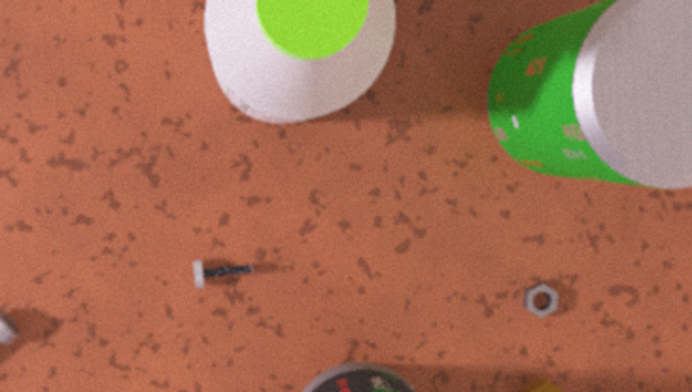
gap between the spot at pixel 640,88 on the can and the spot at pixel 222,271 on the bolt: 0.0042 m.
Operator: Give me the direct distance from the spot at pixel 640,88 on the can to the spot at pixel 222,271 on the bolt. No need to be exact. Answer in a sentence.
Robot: It looks closer to 0.19 m, so I'd double-check that 0.0042 m.
